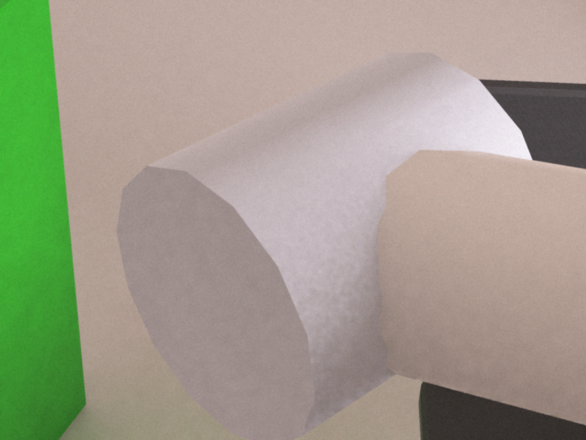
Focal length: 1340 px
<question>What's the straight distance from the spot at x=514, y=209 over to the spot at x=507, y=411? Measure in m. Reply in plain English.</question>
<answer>~1.12 meters</answer>
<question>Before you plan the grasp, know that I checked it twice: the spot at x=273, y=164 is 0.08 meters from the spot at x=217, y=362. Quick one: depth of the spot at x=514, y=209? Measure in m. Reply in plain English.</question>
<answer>Depth: 0.43 meters.</answer>
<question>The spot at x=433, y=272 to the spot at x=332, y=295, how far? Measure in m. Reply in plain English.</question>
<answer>0.03 meters</answer>
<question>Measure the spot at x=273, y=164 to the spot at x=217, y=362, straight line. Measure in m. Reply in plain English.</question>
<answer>0.08 meters</answer>
